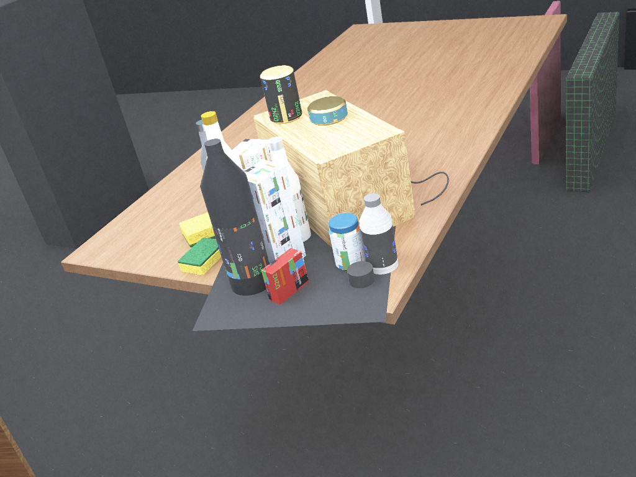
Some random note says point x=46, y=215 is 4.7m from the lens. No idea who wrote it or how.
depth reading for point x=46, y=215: 3.4m
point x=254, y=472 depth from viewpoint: 2.1m
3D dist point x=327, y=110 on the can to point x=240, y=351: 1.3m
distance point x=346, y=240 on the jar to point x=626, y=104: 2.9m
